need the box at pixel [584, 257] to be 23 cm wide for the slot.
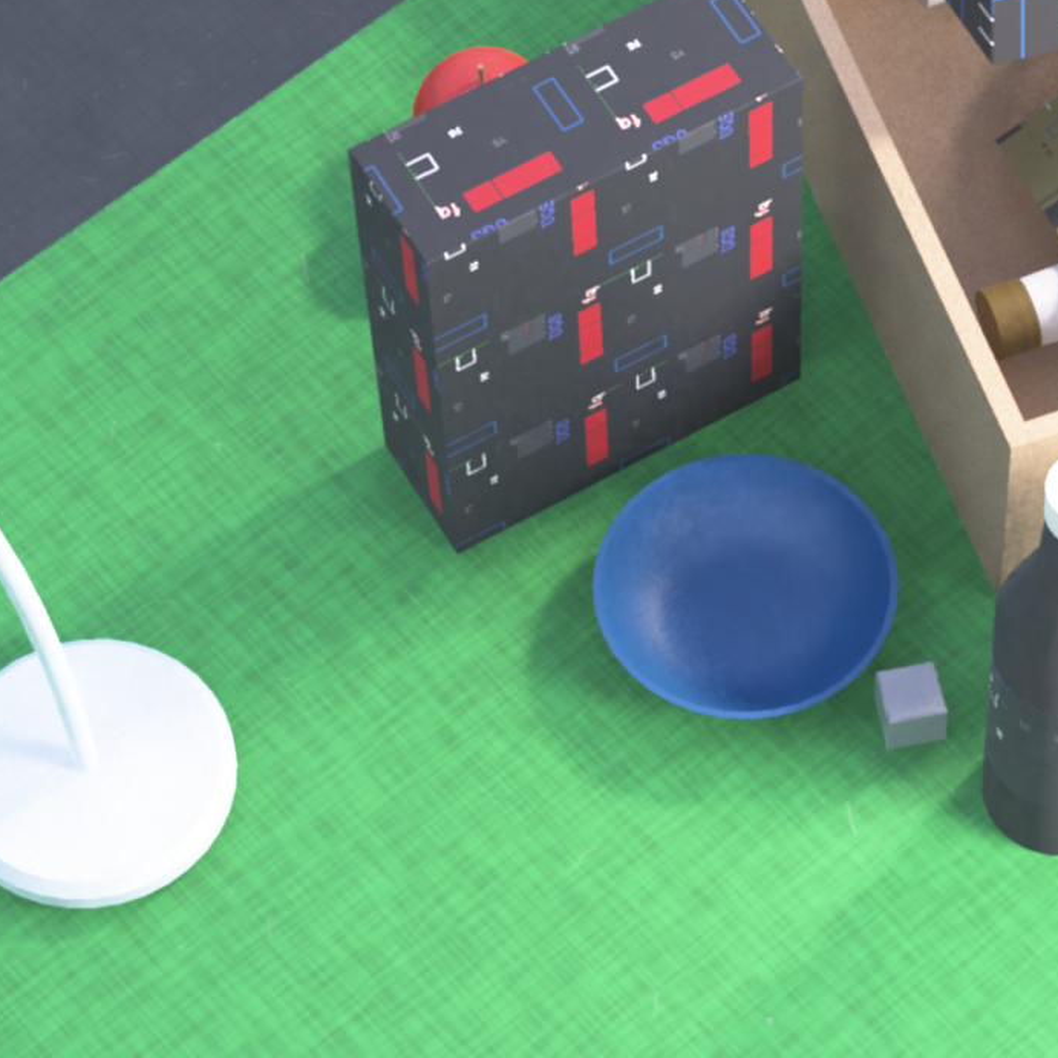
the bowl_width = 12 cm.
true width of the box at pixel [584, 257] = 19 cm.
